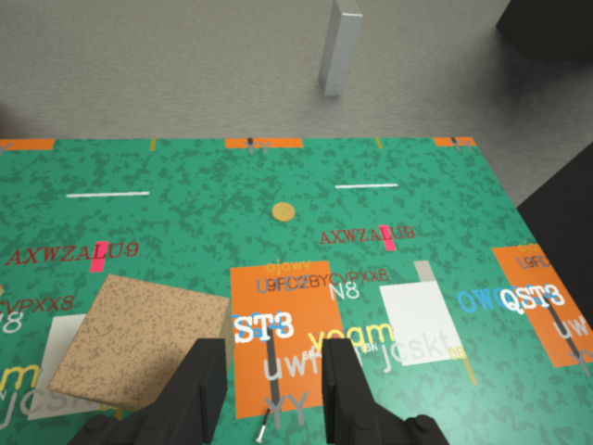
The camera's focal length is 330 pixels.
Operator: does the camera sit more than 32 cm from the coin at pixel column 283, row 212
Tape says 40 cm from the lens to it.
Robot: yes
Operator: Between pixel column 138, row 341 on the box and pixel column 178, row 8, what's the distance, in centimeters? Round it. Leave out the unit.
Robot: 304
